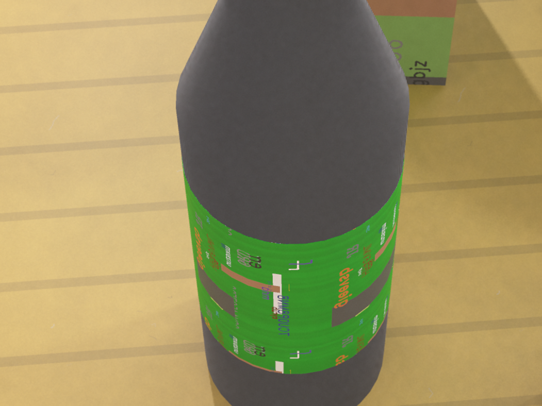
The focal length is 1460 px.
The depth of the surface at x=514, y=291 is 49.9 centimeters.
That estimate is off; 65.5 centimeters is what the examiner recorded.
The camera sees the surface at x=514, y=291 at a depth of 65.5 centimeters.
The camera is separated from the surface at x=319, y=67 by 44.1 centimeters.
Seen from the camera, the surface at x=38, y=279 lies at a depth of 66.3 centimeters.
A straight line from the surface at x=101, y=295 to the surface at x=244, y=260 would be 16.3 centimeters long.
